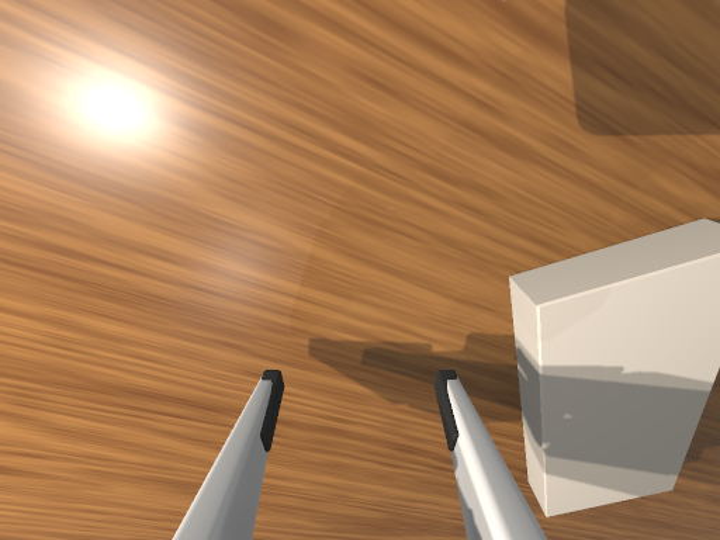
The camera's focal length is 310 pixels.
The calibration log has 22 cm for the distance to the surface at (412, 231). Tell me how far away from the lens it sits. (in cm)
22 cm
